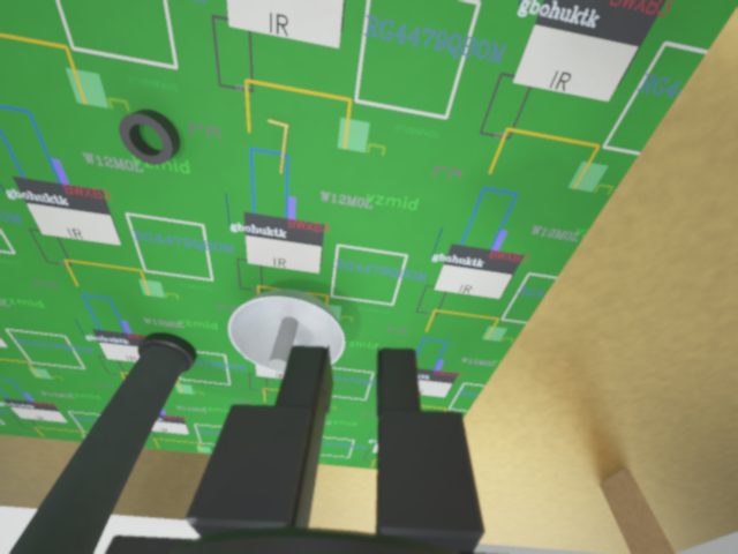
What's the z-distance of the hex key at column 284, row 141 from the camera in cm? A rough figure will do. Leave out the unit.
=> 36
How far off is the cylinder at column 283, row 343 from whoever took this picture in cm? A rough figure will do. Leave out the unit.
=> 48
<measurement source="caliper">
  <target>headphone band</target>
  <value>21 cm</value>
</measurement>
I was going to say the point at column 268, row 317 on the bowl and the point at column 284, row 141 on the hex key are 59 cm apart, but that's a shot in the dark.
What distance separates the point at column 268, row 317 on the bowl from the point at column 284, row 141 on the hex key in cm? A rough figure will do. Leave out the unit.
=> 27
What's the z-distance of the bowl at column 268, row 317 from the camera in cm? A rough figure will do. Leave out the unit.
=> 52
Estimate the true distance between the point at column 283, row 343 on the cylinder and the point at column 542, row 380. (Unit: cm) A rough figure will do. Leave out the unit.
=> 188
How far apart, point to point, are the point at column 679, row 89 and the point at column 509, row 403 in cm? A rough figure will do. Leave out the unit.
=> 207
